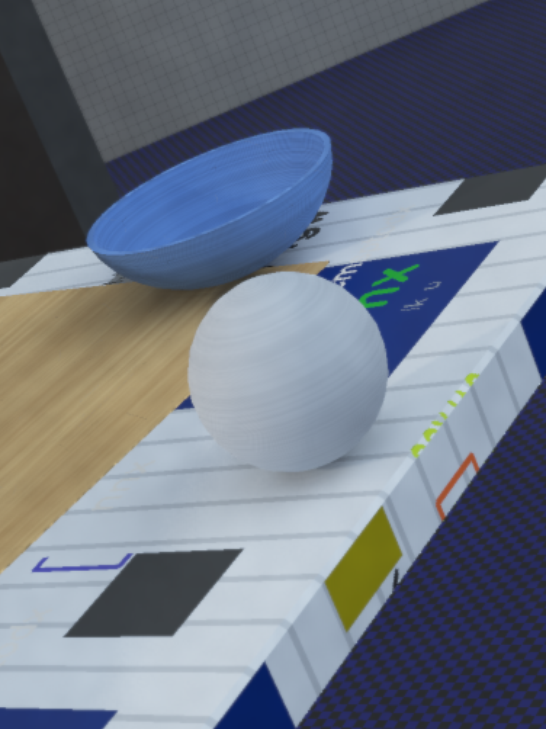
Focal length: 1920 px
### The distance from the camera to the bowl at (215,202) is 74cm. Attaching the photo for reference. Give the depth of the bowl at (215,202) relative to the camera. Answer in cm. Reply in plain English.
According to the information above, 74cm.

